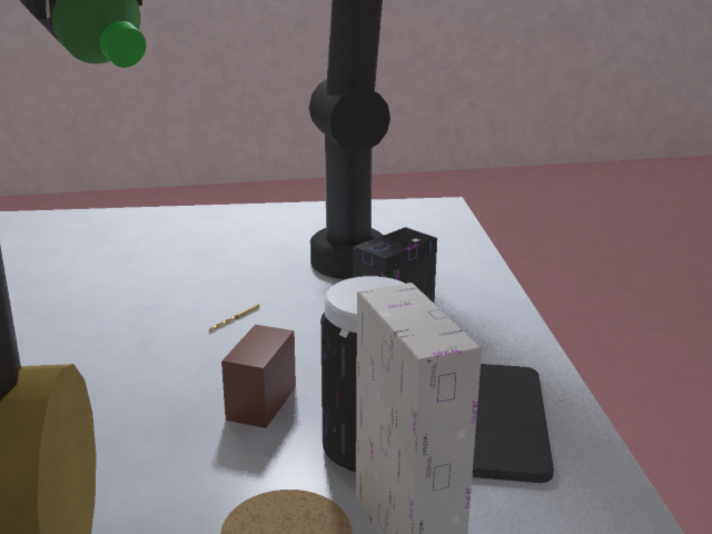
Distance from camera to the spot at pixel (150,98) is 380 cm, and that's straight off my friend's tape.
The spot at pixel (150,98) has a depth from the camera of 380 cm.
